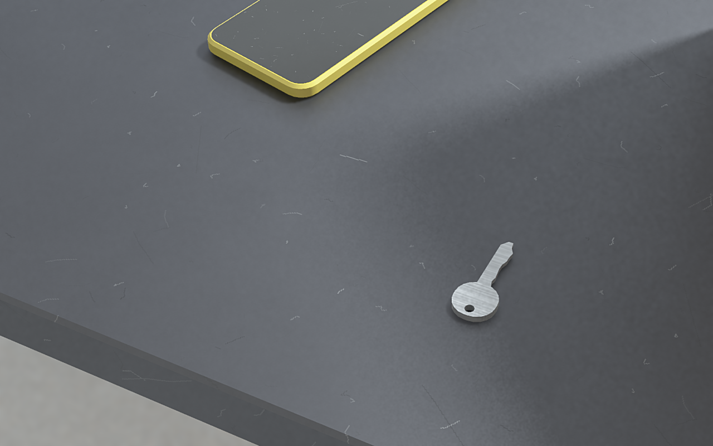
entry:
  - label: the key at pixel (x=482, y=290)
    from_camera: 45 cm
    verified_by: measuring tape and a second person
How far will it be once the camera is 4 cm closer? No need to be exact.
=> 41 cm
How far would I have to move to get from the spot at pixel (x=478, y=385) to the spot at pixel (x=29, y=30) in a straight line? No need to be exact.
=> 28 cm
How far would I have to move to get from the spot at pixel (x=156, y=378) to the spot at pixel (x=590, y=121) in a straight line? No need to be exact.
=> 20 cm
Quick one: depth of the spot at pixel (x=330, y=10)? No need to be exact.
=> 57 cm
